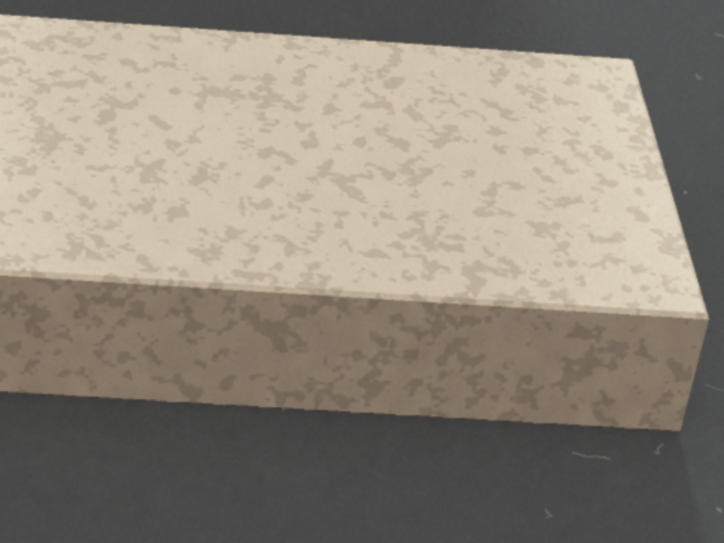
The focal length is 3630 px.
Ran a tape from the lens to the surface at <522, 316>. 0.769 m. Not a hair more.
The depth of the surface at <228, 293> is 0.758 m.
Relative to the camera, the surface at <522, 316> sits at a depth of 0.769 m.
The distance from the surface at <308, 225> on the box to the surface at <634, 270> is 0.071 m.
